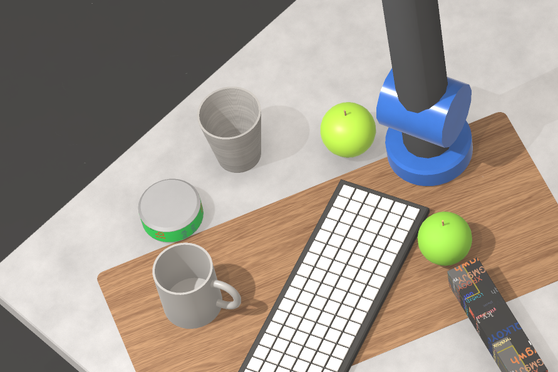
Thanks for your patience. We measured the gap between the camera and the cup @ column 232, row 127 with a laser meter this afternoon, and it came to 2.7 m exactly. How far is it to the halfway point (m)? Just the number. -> 1.35
